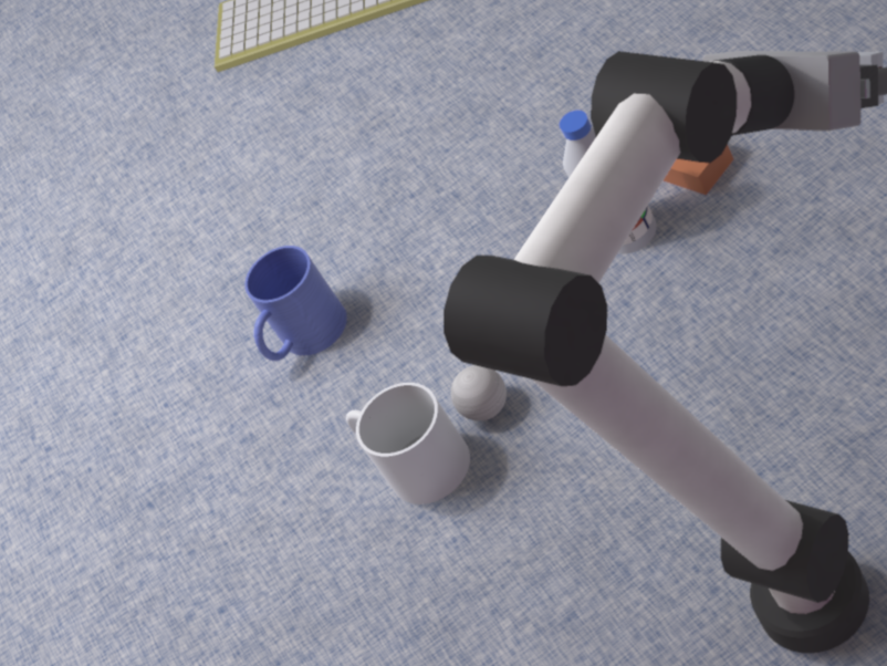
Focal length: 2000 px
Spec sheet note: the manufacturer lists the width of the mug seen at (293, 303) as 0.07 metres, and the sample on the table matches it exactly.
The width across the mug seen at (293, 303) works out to 0.07 metres.
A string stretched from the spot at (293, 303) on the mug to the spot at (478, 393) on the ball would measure 0.2 metres.
